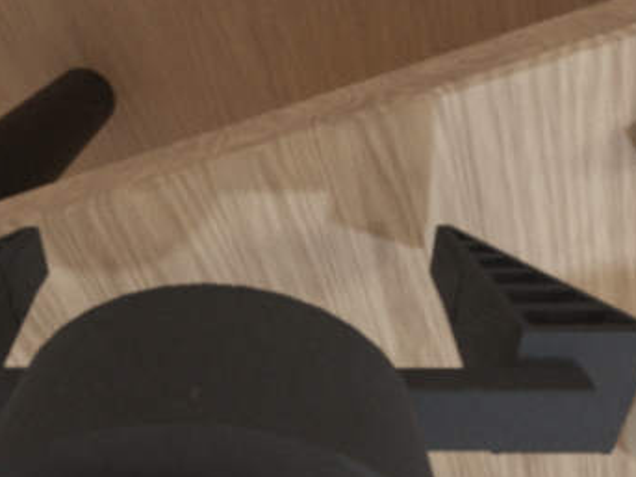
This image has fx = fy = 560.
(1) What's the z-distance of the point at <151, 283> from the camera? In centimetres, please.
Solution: 15.9
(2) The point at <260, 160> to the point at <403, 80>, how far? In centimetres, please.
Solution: 4.5
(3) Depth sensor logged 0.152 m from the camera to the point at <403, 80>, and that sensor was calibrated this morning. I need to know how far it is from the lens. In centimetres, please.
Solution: 15.2
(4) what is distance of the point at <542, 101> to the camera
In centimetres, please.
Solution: 14.1
